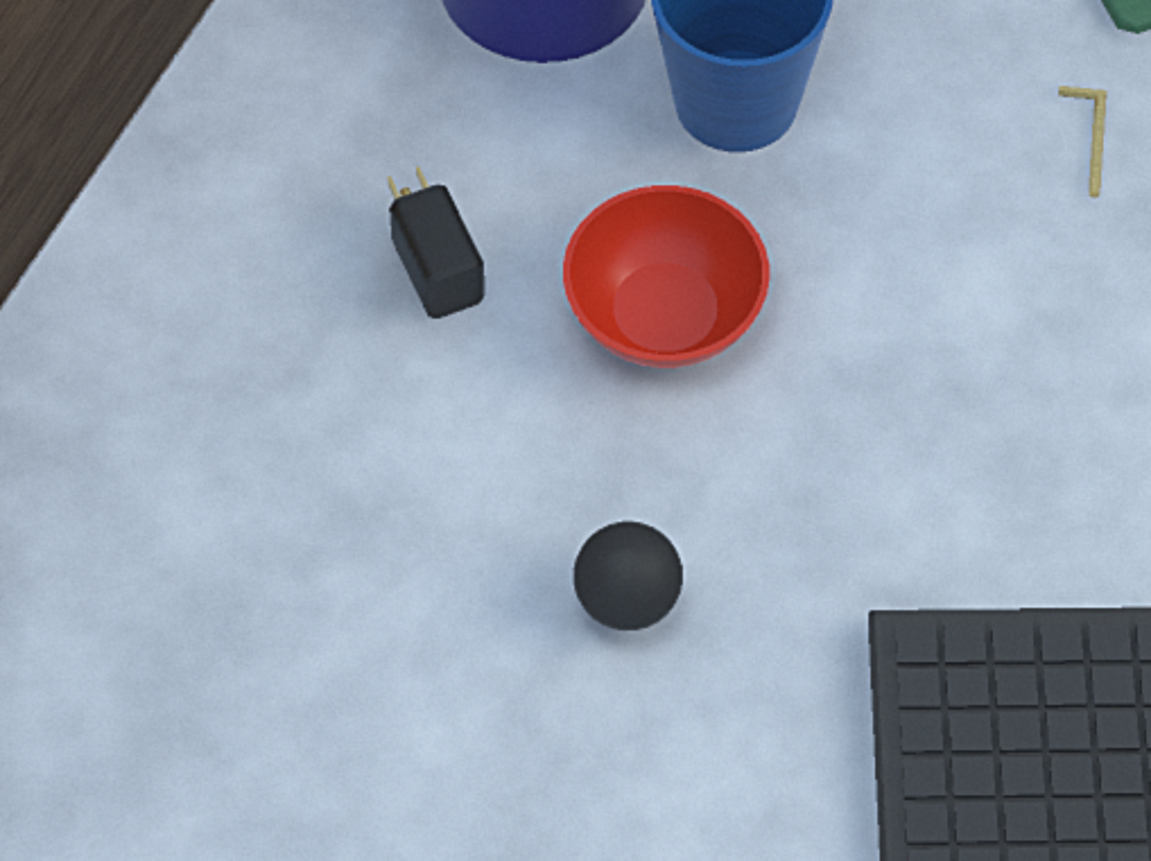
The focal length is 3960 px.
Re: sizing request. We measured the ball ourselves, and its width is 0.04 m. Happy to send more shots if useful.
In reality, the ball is 0.04 m wide.
